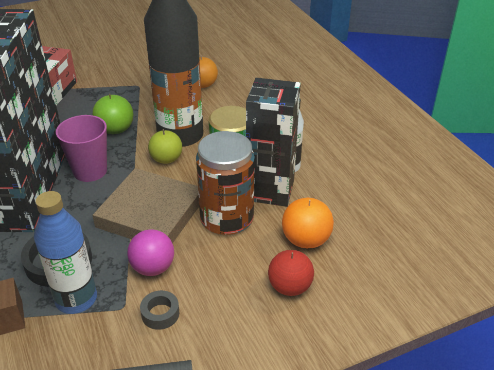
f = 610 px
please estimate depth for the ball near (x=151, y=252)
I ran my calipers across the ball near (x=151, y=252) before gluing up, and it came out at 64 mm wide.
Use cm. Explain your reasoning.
Physical size = 6.4 cm (from the question)
Edge pixels: (134, 269), (167, 236)
Size in the image = sqrt((167 - 134)**2 + (269 - 236)**2) = 47 px
Distance from the camera = focal length * physical size / size in the image = 610 * 6.4 / 47 = 83.1 cm
